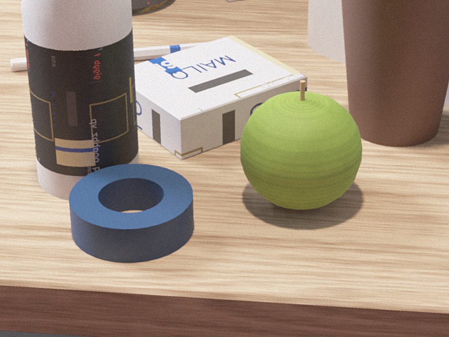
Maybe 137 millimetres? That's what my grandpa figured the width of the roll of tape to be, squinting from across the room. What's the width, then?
59 millimetres.
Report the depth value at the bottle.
557 millimetres.
